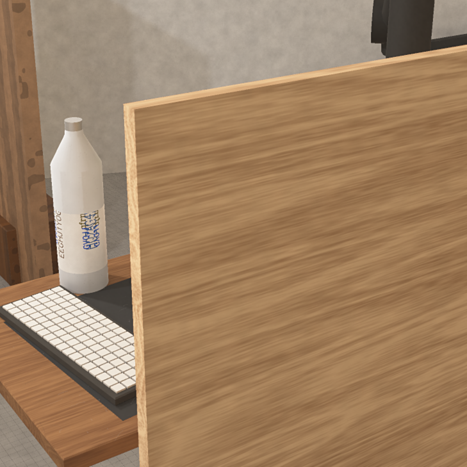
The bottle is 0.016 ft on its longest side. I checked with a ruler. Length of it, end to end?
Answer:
That 0.016 ft doesn't fit this picture. I'd estimate 1 ft.
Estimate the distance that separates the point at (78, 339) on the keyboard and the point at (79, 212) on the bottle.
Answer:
Roughly 0.8 ft.
